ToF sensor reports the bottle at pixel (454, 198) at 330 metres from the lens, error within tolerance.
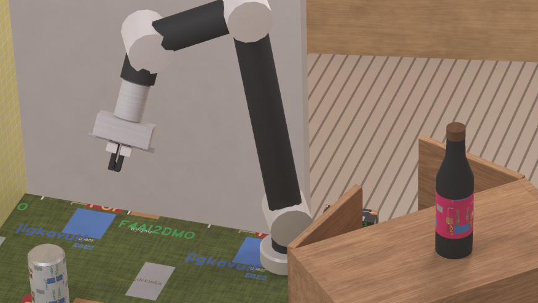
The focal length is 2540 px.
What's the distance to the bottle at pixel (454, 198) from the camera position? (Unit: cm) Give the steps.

330 metres can't be right, so I'll go by the picture.
Real span ≈ 5.9 cm
Opposite edges: (436, 190), (473, 191)
Apparent span = √((473 − 436)² + (191 − 190)²) = 37 px
Distance = focal length × real span ÷ apparent span = 2540 × 5.9 ÷ 37 = 405.0 cm
